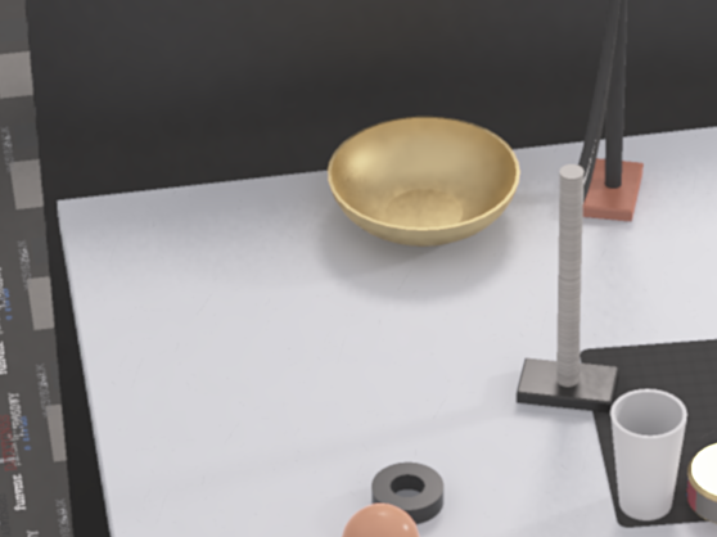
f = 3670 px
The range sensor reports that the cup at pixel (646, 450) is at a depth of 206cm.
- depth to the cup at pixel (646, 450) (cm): 206
